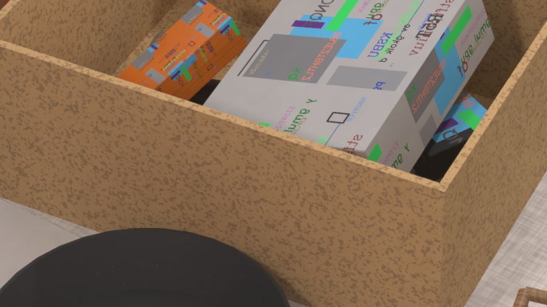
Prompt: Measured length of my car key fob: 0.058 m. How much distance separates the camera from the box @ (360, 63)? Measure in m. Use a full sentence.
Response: The camera is separated from the box @ (360, 63) by 1.59 m.

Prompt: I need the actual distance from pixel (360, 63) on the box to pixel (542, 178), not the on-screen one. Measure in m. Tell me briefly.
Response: Straight-line distance, pixel (360, 63) on the box to pixel (542, 178): 0.21 m.

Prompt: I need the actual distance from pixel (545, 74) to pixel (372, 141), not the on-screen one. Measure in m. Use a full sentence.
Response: In the real scene, pixel (545, 74) and pixel (372, 141) are separated by 0.17 m, point to point.

